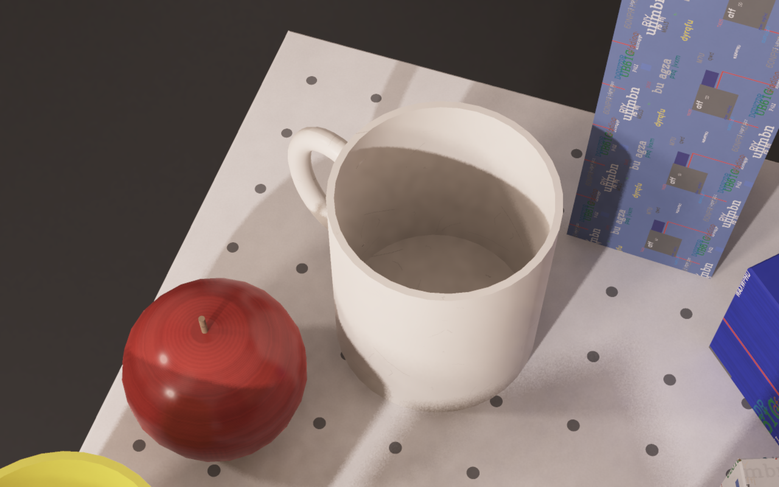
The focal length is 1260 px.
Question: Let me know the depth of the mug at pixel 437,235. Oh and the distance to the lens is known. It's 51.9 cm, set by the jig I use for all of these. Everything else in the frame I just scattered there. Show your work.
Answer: Depth = 51.9 cm, as given
So the depth is 51.9 cm.
